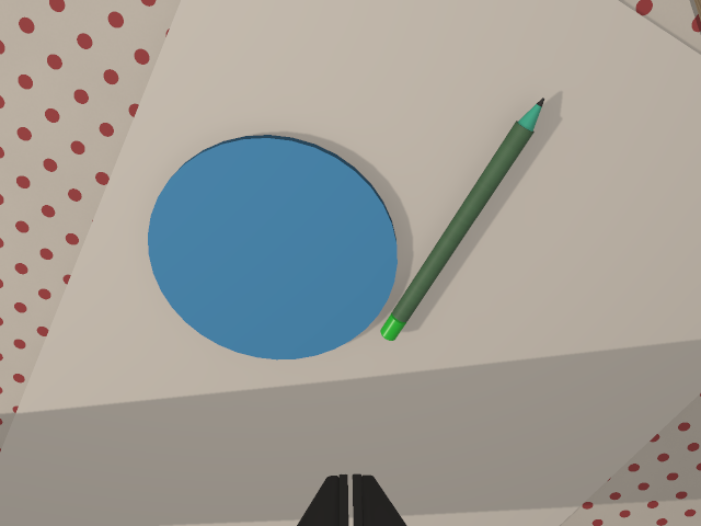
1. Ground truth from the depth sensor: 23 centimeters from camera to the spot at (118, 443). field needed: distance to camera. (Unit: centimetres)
23 centimetres
